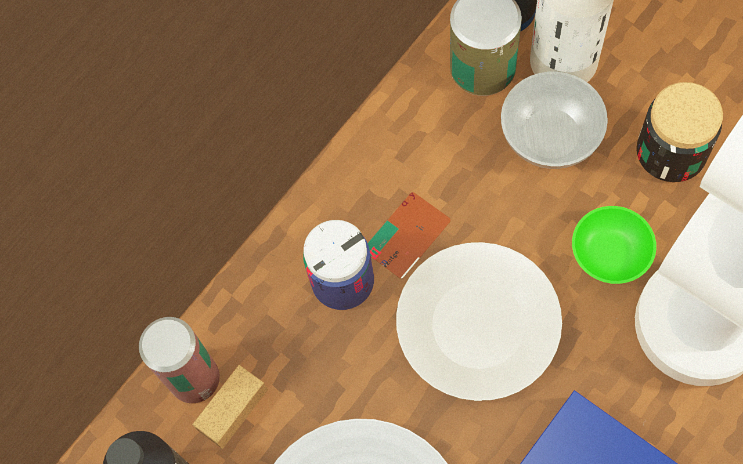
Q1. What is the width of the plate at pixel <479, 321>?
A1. The plate at pixel <479, 321>: about 16.7cm.

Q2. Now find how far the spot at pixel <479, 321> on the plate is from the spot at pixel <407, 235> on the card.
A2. It comes to 12.3cm.

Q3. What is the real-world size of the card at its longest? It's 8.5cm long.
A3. 8.5cm end to end.

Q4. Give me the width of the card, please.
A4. 5.3cm wide.

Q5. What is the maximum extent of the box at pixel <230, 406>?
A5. 7.6cm.

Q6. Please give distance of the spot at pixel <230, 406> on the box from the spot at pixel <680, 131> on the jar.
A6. Straight line: 52.7cm.

